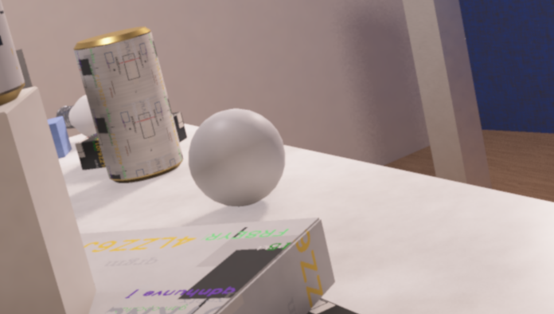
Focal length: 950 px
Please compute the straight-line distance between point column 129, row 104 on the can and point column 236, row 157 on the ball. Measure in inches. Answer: 8 inches
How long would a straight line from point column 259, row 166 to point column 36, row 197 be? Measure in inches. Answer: 11 inches
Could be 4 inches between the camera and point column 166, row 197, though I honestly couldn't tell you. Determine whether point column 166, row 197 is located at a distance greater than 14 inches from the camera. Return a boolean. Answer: true
